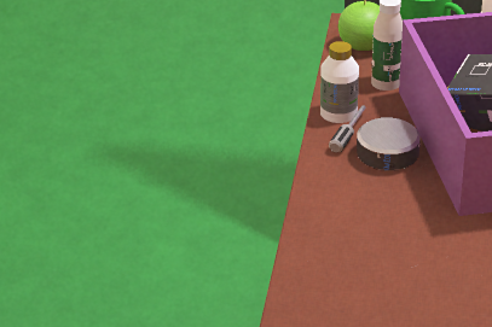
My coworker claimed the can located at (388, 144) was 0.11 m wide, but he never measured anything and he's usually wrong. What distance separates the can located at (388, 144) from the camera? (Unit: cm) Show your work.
Actual size ≈ 8.2 cm
Edge pixels: (357, 144), (418, 144)
Size in the image = 418 - 357 = 61 px
Focal length ≈ 1300 px
Distance from the camera = focal length * actual size / size in the image = 1300 * 8.2 / 61 = 174.8 cm
